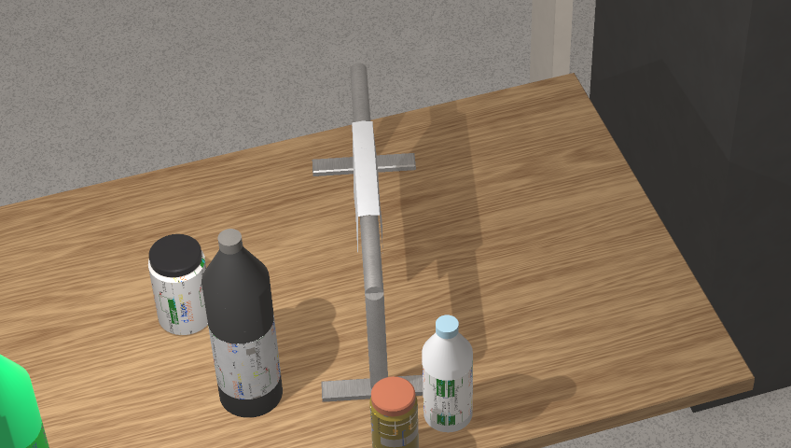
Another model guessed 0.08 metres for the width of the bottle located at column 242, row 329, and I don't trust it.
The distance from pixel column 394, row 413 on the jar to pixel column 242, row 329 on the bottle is 0.23 metres.
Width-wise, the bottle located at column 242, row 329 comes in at 0.09 metres.
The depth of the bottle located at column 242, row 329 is 2.32 metres.
